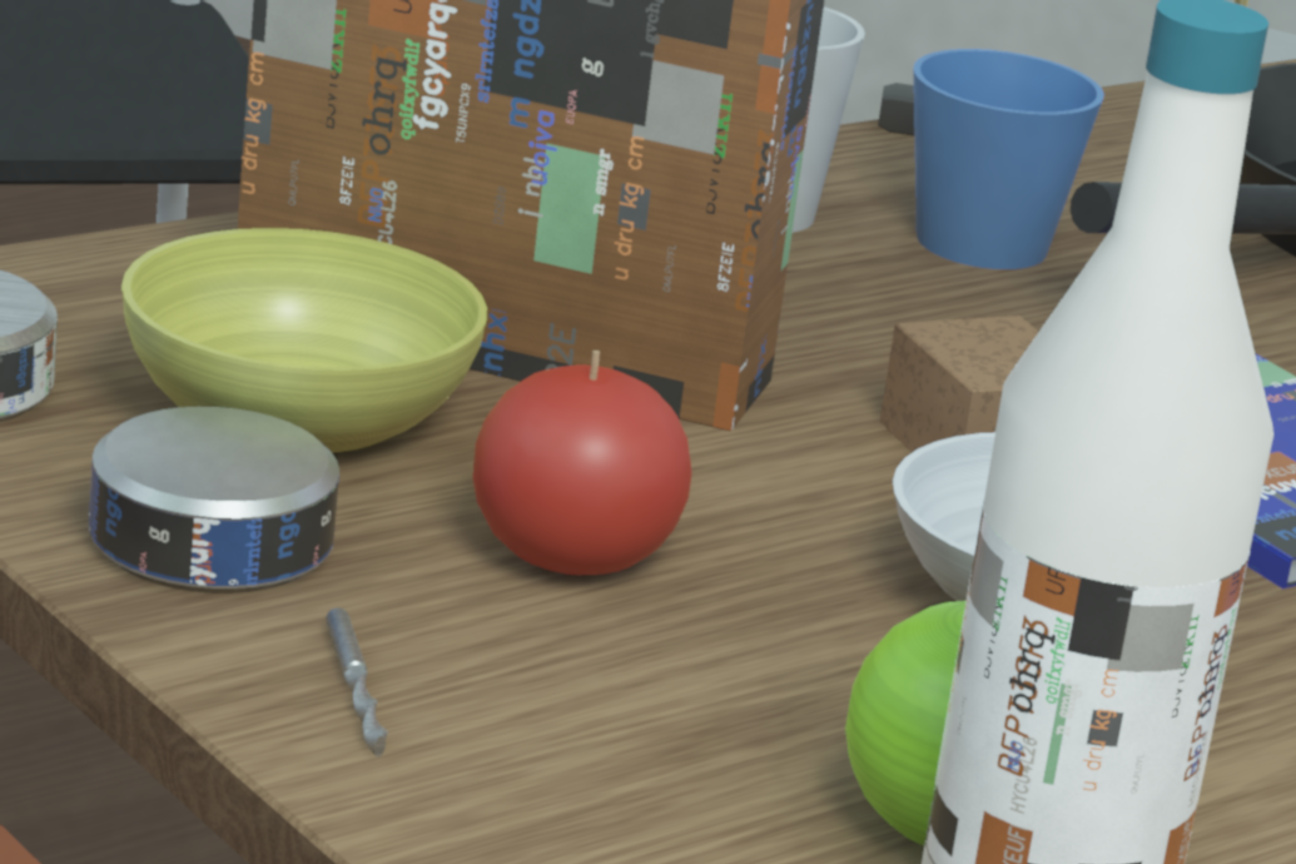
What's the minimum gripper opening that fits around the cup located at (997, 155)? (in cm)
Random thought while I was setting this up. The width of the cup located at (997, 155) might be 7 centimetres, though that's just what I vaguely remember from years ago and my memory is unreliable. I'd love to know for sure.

7.4cm.

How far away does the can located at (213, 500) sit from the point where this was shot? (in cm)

120.1cm.

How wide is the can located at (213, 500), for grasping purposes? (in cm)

8.4cm.

